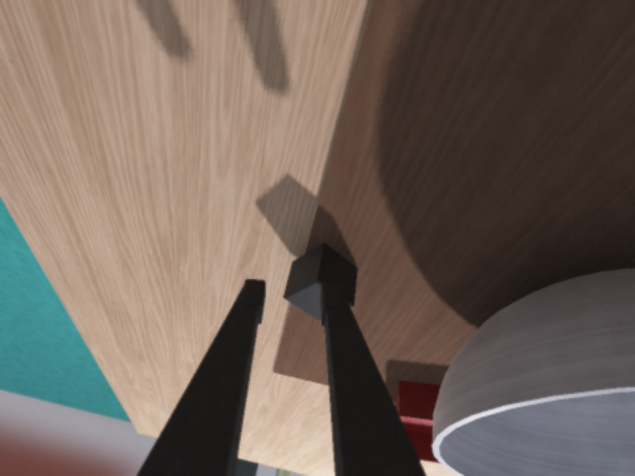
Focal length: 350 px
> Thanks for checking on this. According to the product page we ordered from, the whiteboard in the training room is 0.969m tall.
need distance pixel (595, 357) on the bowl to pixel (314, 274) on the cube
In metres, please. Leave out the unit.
0.11
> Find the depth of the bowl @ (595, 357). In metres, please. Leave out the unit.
0.111
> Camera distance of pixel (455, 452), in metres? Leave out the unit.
0.202
